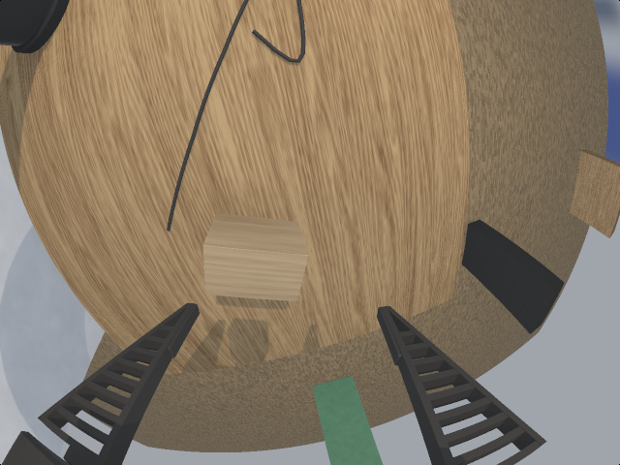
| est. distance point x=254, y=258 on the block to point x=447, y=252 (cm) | 24 |
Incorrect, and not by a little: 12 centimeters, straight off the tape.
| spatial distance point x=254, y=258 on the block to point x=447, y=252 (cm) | 12 |
